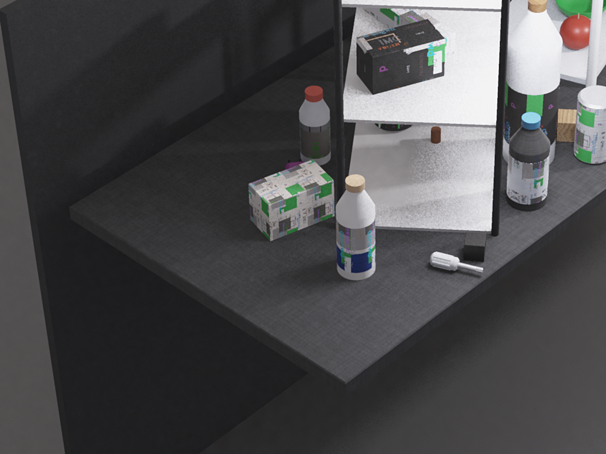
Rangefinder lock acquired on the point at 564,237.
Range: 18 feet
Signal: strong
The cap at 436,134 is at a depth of 13.2 feet.
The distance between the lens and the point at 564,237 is 18 feet.
